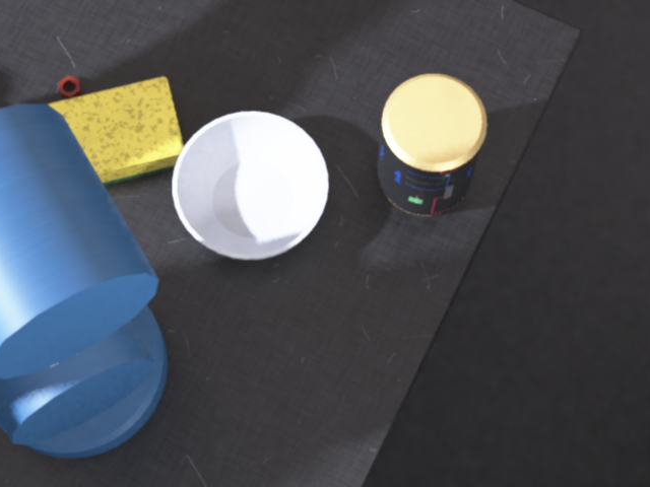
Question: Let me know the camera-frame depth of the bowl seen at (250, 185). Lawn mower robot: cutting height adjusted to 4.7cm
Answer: 107cm

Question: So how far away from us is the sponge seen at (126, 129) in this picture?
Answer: 105.4cm

